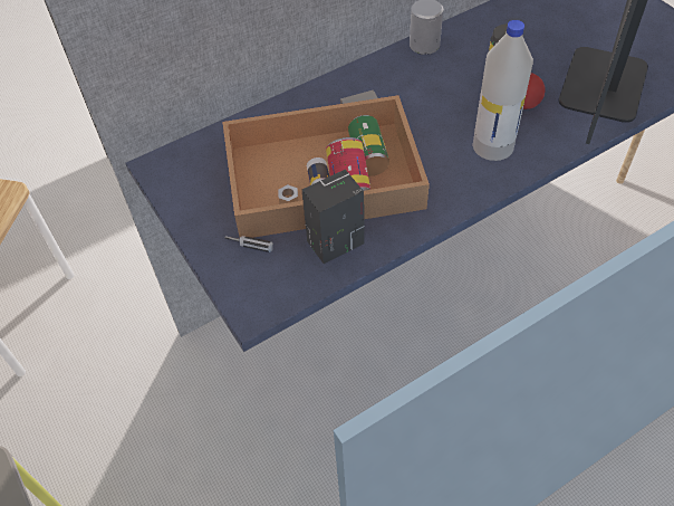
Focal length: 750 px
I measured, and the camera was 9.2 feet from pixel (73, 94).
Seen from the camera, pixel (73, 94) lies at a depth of 9.2 feet.
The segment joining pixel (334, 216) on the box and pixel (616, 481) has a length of 3.8 feet.
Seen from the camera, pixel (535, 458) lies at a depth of 4.7 feet.
